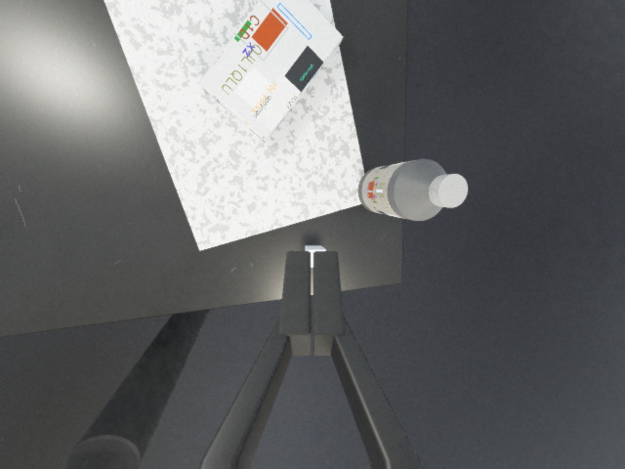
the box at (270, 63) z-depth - 280 mm
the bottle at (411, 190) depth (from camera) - 242 mm
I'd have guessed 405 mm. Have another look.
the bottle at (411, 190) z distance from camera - 242 mm
